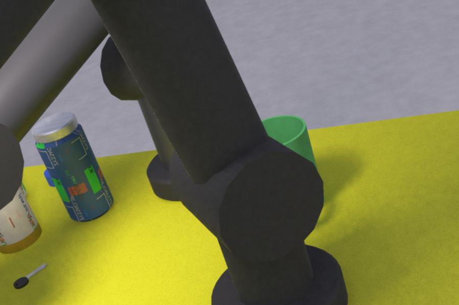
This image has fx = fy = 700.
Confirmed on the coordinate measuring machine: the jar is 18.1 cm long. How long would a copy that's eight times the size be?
144.8 cm
